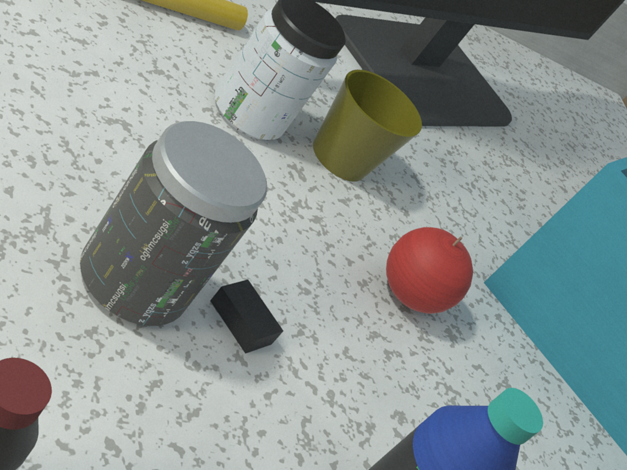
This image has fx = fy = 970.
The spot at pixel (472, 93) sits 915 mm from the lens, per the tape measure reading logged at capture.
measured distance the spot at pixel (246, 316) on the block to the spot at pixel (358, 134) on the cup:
192 mm
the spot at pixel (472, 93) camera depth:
915 mm
